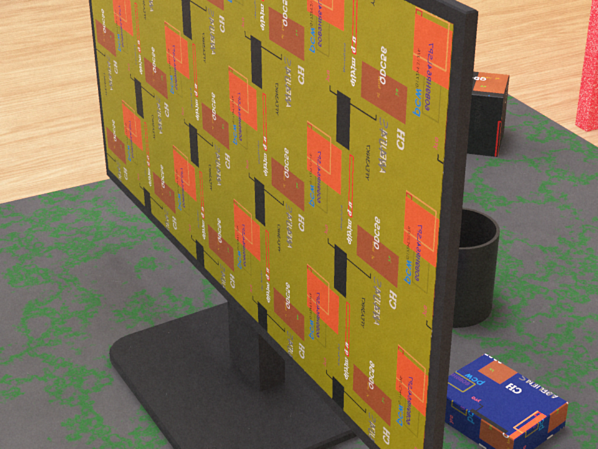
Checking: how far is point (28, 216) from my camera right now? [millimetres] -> 1227 millimeters
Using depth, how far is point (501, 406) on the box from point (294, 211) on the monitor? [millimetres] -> 264 millimeters
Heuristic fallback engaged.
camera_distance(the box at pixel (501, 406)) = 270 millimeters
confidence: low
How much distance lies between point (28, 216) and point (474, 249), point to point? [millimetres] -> 514 millimeters
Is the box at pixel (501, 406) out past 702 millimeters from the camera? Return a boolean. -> True
